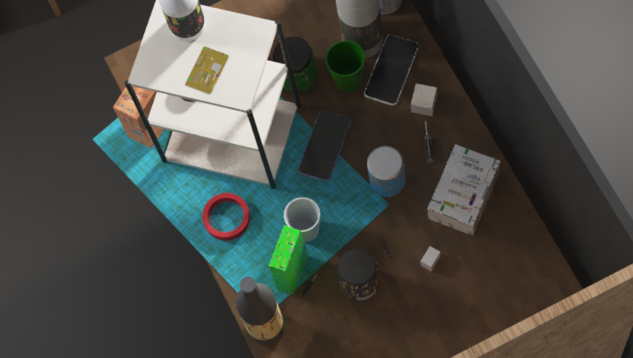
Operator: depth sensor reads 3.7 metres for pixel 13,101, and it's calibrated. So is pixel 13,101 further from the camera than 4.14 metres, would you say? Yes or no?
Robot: No.
